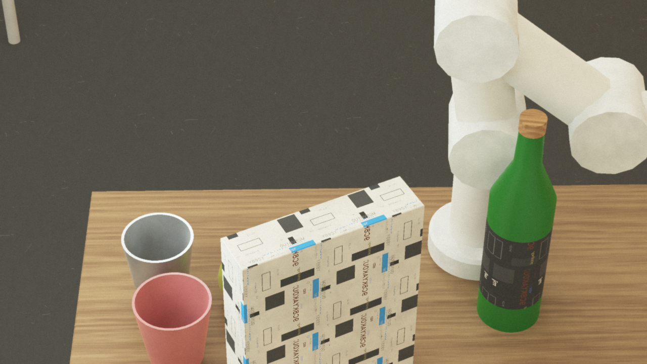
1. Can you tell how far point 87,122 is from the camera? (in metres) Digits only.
3.33
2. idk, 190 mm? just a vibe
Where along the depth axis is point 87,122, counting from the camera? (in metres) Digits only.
3.33
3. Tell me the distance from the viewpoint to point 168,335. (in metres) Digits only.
1.65
